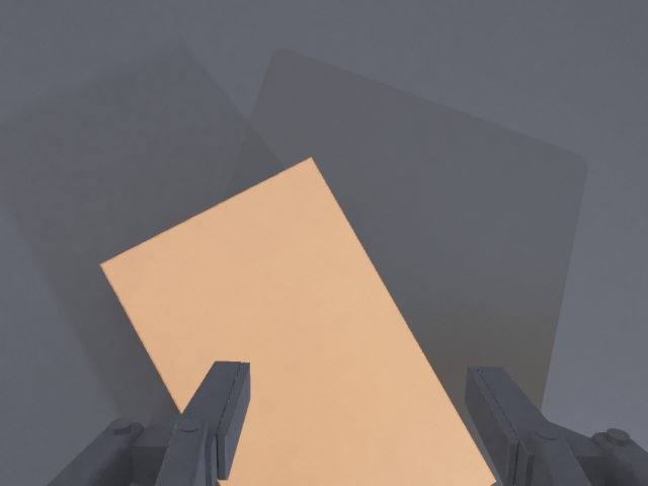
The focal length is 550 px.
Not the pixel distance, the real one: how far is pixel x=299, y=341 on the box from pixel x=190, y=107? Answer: 145 mm
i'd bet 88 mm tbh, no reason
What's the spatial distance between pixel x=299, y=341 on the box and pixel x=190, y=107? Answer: 145 mm
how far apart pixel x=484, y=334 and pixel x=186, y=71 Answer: 221 mm
